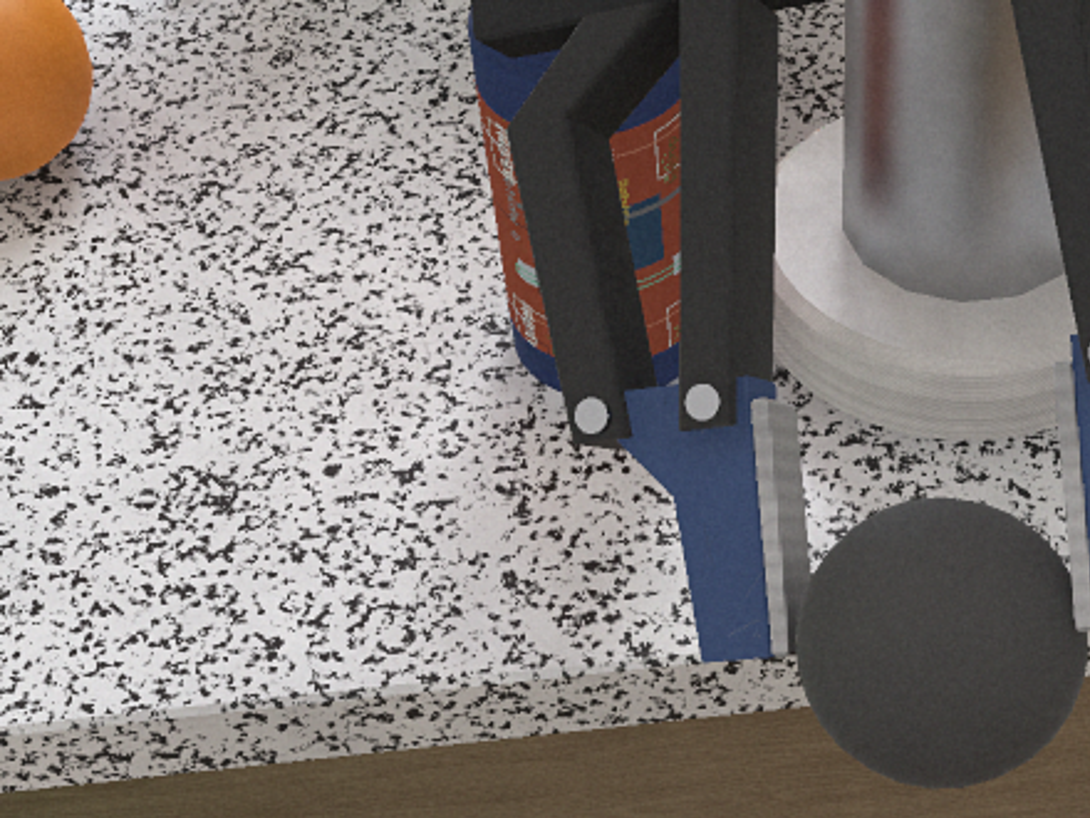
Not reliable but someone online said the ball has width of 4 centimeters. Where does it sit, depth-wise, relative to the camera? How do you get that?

True span ≈ 3.3 cm
Edge pixels: (804, 682), (1070, 605)
Span in pixels = √((1070 − 804)² + (682 − 605)²) = 277 px
Focal length ≈ 2160 px
Depth = focal length × true span / span in pixels = 2160 × 3.3 / 277 = 25.7 cm
